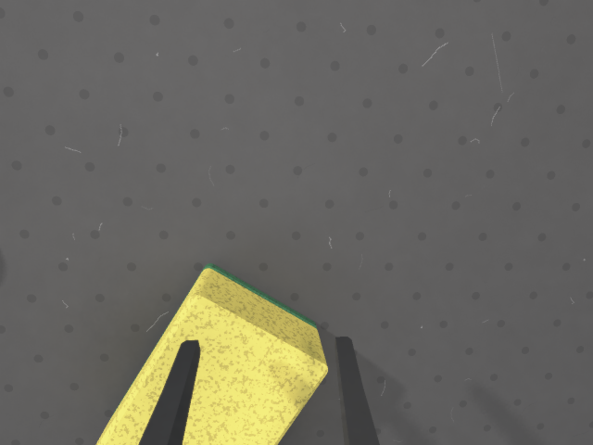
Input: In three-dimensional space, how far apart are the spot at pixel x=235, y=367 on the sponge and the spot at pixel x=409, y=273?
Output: 0.089 m.
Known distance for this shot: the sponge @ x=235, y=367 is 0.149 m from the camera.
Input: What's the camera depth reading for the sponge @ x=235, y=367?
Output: 0.149 m.
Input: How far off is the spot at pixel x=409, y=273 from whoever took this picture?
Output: 0.19 m.
